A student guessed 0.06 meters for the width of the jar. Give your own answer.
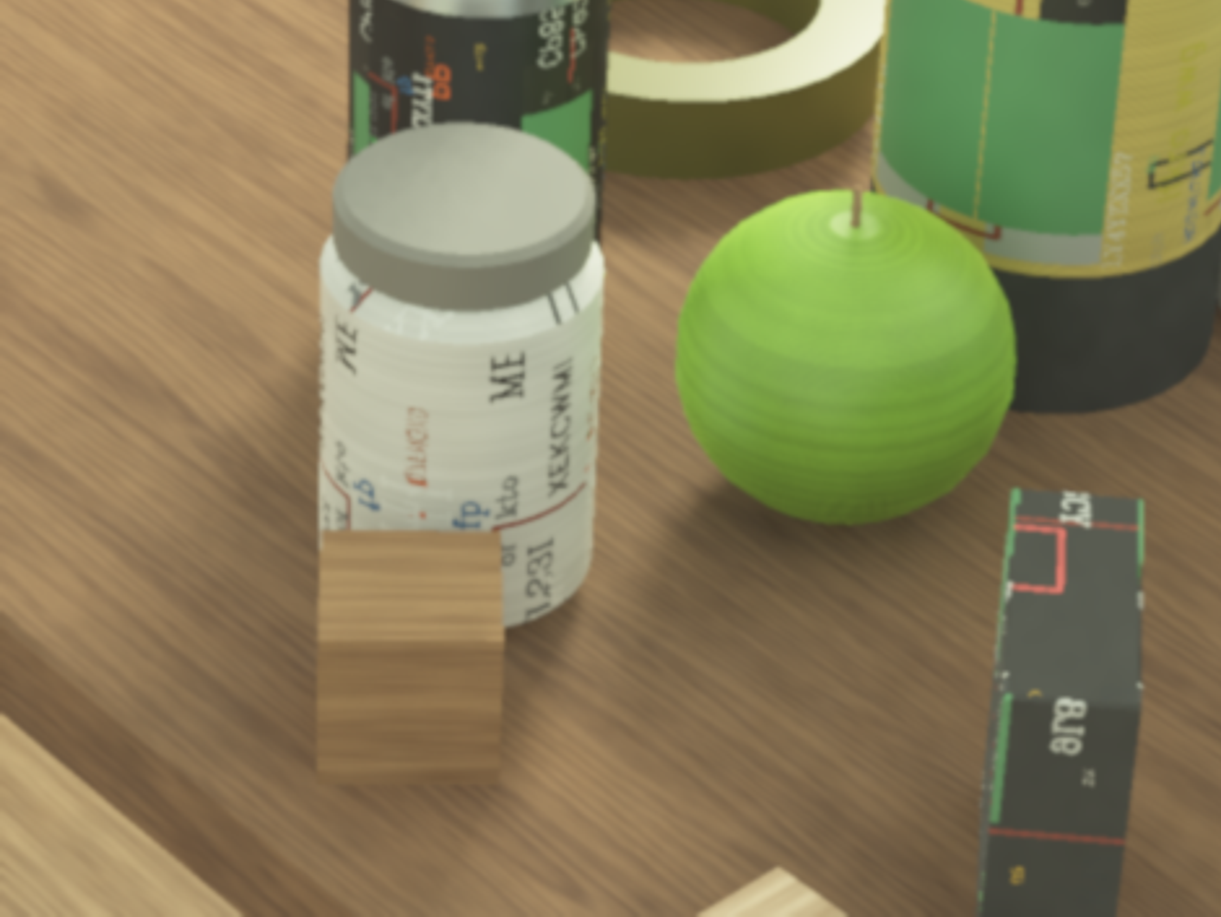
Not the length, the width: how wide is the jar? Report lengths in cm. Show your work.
Distance ≈ 107.3 cm
Endpoints: (321, 371), (599, 381)
Size in pixels = √((599 - 321)² + (381 - 371)²) = 278 px
Focal length ≈ 4900 px
True size = distance × size in pixels / focal length = 107.3 × 278 / 4900 = 6.1 cm
